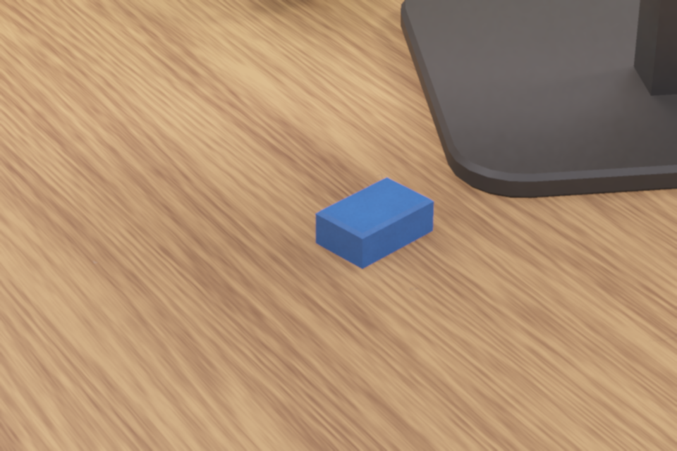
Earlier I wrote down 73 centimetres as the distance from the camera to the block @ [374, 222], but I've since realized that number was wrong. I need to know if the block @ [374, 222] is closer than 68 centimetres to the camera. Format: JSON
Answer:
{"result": true}
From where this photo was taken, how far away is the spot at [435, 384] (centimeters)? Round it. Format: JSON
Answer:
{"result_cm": 52}
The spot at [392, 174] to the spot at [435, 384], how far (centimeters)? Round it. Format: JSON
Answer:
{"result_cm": 13}
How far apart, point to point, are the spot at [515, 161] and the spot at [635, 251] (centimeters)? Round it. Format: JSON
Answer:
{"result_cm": 6}
